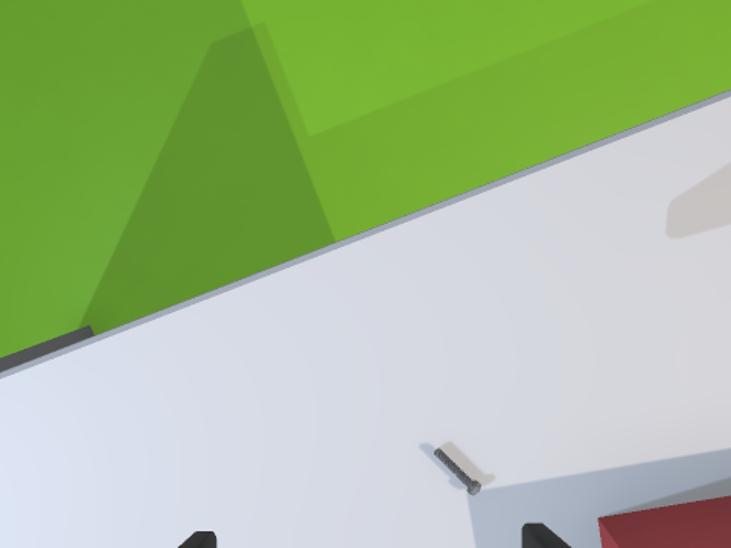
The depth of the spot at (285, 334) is 7.7in.
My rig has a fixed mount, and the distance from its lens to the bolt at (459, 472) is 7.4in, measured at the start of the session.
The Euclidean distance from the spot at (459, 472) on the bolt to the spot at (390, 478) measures 0.9in.
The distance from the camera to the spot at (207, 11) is 29.3in.
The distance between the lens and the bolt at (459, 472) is 7.4in.
